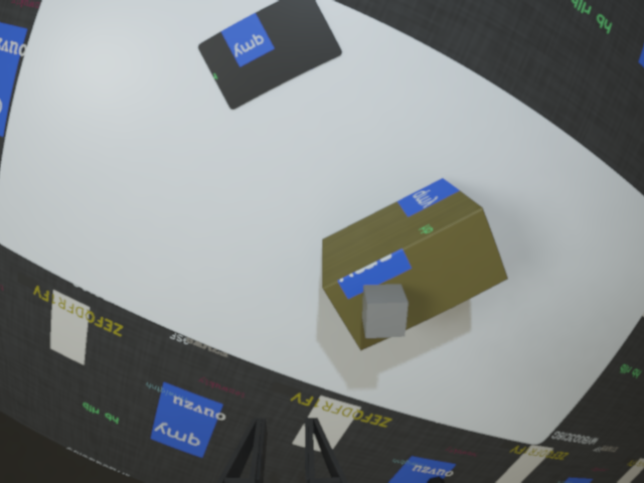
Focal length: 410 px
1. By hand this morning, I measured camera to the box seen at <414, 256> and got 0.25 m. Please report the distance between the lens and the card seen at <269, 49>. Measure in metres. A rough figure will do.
0.29 m.
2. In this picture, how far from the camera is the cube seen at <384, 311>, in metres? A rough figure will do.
0.24 m from the camera.
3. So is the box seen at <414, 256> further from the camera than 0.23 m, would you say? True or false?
True
